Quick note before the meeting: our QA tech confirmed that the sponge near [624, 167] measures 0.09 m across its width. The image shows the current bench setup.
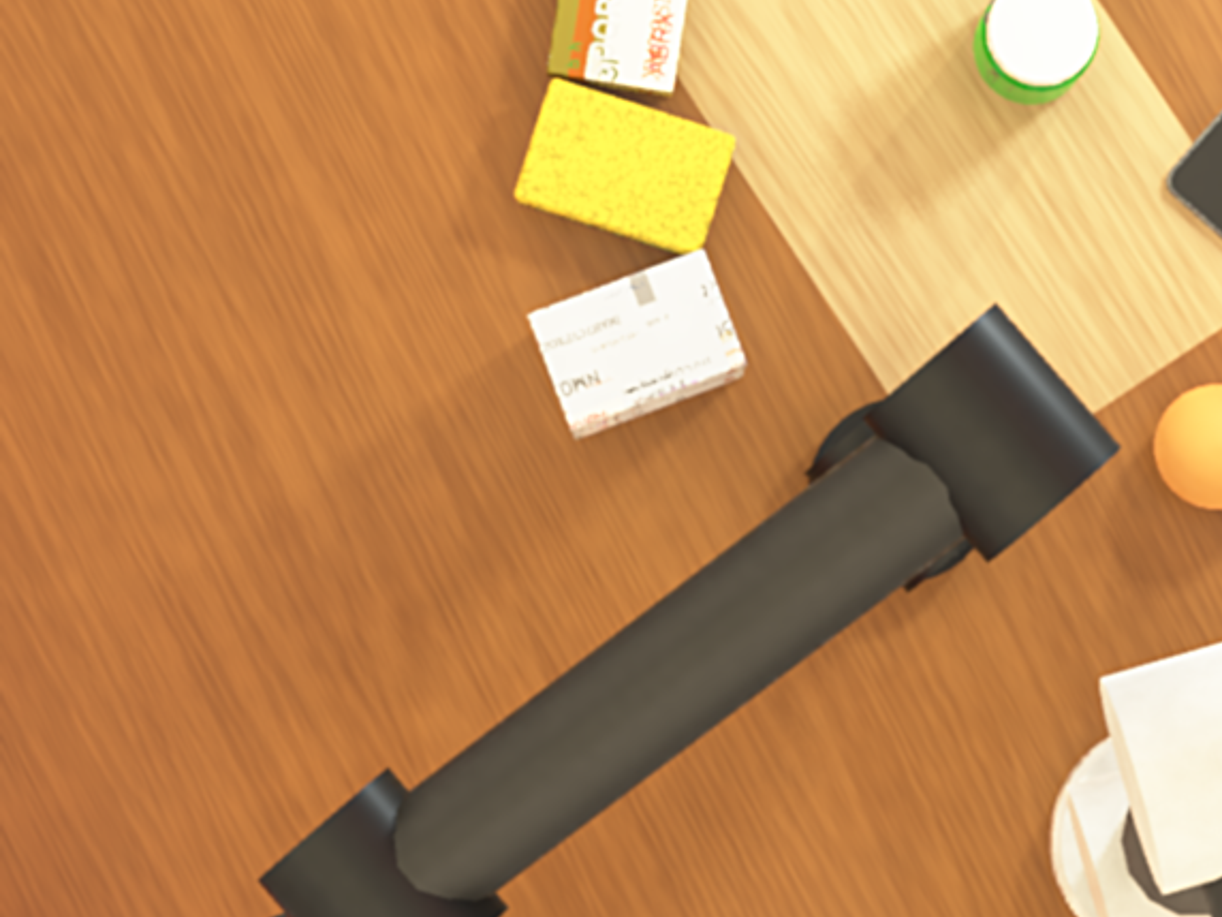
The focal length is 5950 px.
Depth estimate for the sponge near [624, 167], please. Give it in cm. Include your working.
True size ~ 9.0 cm, as given
Opposite edges: (605, 230), (644, 108)
Size in pixels = sqrt((644 - 605)**2 + (230 - 108)**2) = 128 px
Distance = focal length * true size / size in pixels = 5950 * 9.0 / 128 = 418.4 cm
